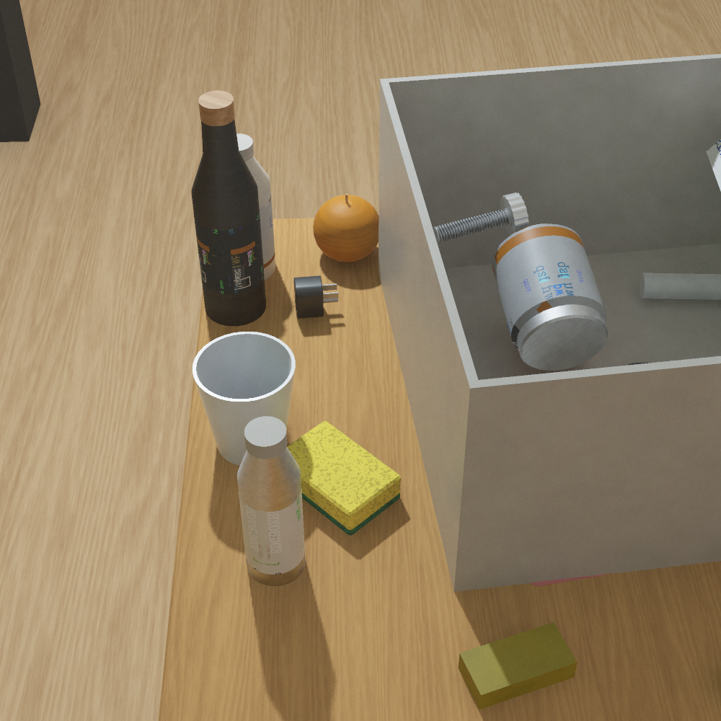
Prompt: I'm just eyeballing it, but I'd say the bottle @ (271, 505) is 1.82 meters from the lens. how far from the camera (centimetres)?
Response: 88.9cm

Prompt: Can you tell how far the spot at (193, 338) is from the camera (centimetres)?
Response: 256.8cm

